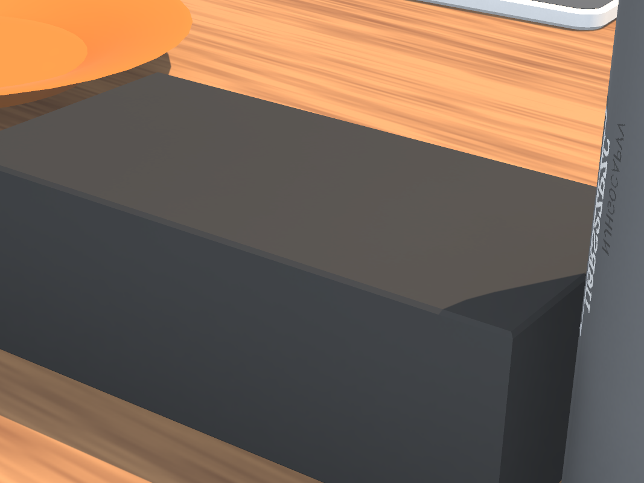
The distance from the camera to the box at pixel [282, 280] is 267 millimetres.
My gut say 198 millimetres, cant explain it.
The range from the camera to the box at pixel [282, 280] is 267 millimetres.
